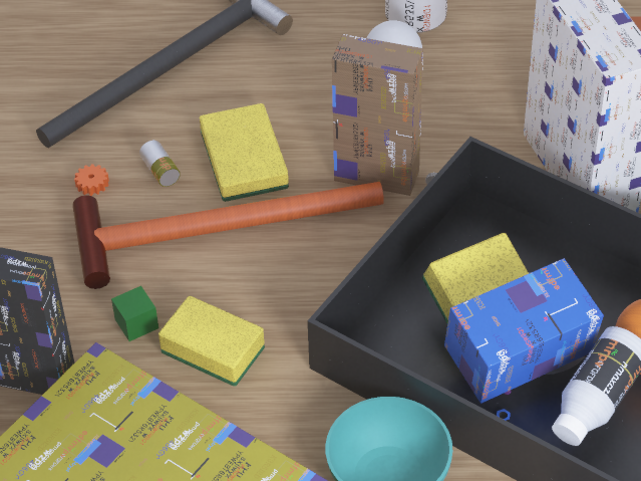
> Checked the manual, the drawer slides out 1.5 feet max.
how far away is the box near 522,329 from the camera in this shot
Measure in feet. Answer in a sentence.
The distance from the camera to the box near 522,329 is 5.2 feet.
